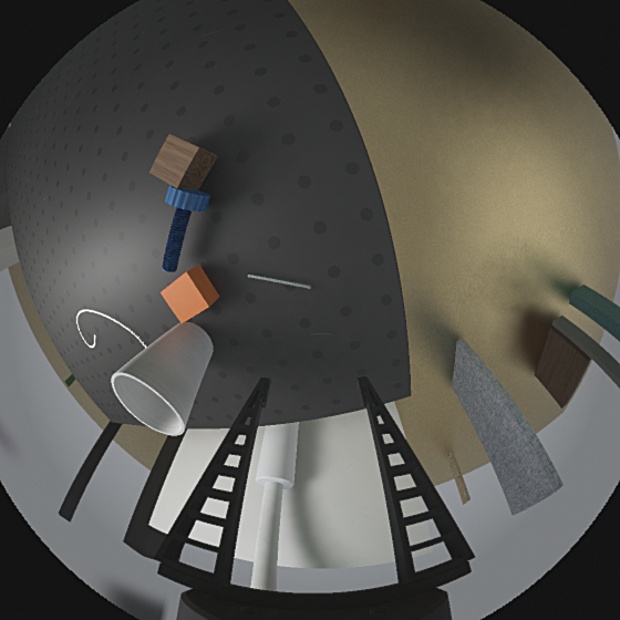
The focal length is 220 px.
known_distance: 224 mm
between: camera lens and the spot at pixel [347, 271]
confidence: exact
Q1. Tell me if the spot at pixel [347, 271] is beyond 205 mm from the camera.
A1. yes

